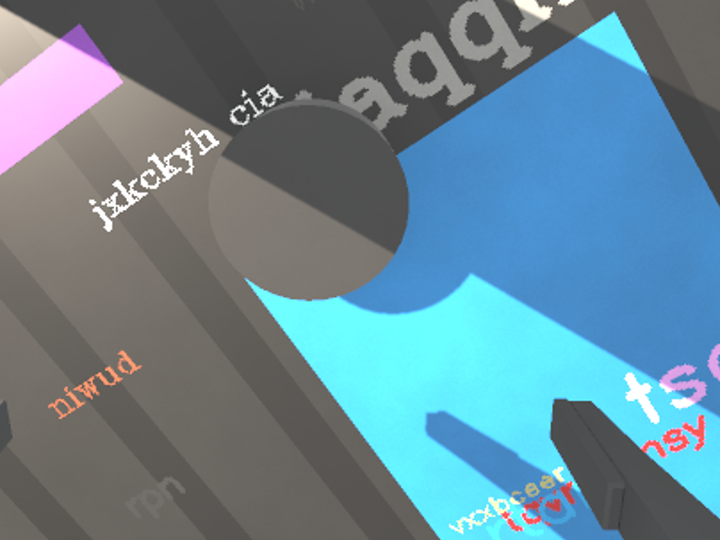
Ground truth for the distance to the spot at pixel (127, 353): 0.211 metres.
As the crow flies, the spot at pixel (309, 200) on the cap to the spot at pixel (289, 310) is 0.053 metres.
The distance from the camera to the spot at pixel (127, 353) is 0.211 metres.
